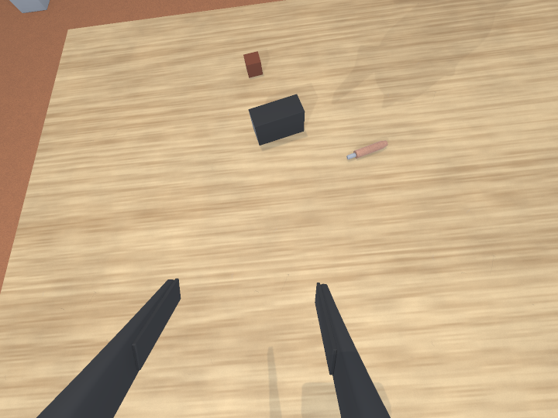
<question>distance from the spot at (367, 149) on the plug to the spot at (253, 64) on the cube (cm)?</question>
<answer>approx. 19.8 cm</answer>
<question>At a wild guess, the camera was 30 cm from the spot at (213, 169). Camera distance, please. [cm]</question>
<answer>approx. 32.2 cm</answer>
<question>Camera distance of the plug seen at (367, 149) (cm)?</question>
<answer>approx. 30.5 cm</answer>
